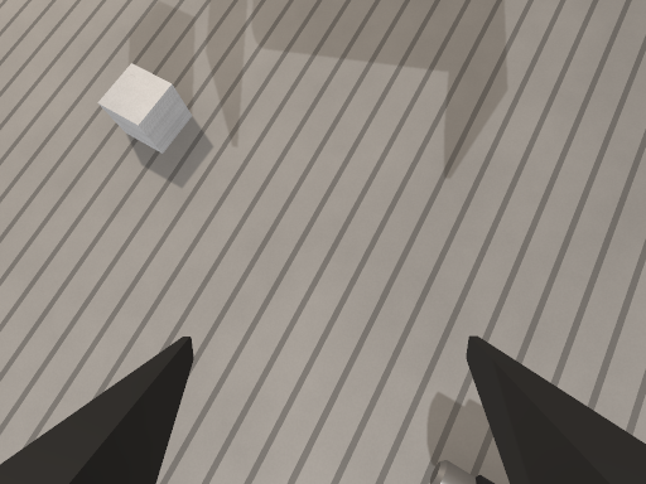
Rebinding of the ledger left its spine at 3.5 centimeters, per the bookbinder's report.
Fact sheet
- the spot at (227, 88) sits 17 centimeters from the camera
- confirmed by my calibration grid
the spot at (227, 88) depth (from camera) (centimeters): 17
